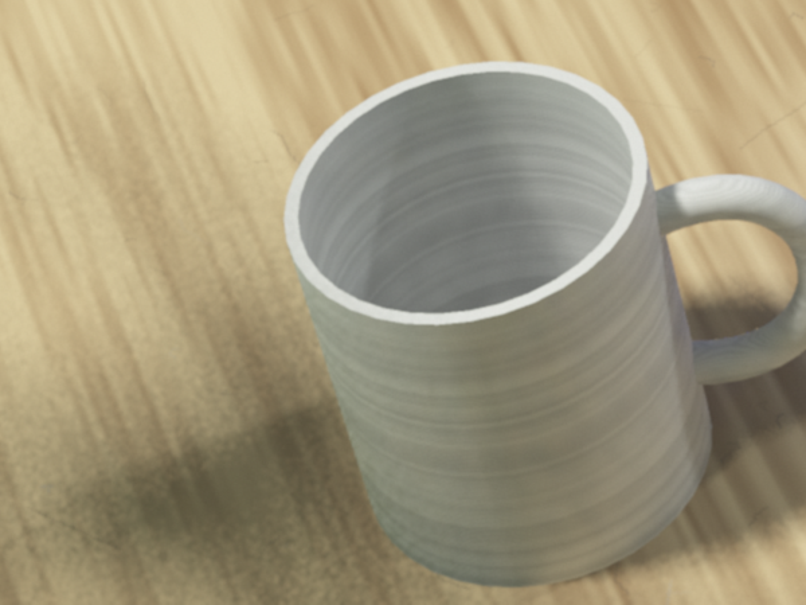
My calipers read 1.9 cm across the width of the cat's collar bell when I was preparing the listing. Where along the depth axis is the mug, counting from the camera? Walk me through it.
Physical size ≈ 11.4 cm
Edge pixels: (313, 146), (707, 457)
Size in the image = √((707 − 313)² + (457 − 146)²) = 502 px
Focal length ≈ 4810 px
Distance = focal length × physical size ÷ size in the image = 4810 × 11.4 ÷ 502 = 109.2 cm
